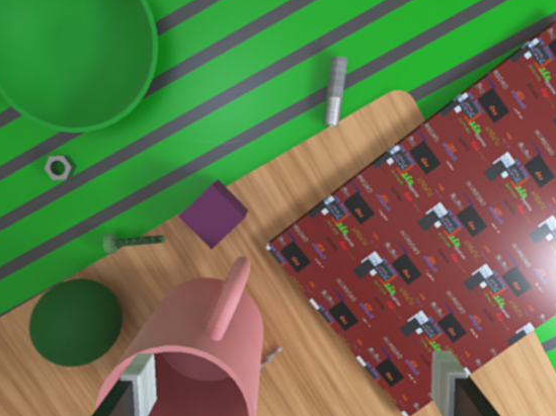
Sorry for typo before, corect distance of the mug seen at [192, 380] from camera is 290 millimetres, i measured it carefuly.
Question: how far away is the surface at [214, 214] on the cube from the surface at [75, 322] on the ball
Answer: 93 millimetres.

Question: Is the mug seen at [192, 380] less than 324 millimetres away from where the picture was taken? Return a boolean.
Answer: True

